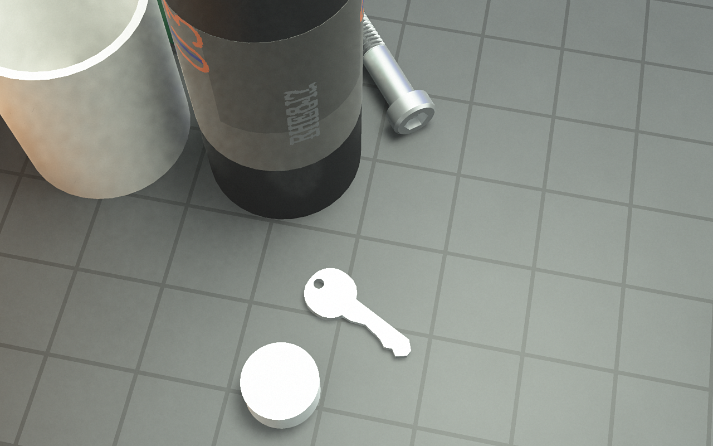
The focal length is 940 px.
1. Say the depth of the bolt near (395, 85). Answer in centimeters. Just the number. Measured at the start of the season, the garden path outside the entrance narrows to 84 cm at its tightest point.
37
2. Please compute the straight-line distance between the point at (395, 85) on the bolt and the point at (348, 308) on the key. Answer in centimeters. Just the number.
9
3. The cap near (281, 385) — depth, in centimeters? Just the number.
32
